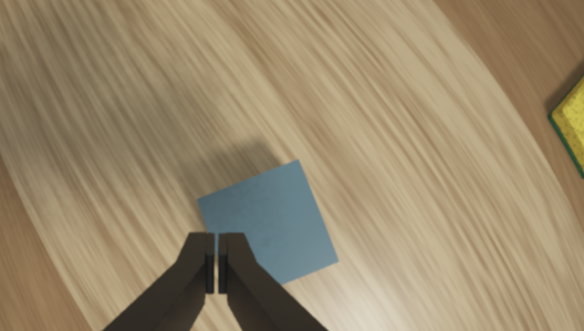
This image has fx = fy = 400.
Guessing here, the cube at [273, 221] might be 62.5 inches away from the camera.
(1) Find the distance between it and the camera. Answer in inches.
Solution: 8.1 inches
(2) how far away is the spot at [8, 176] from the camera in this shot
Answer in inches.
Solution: 10.1 inches
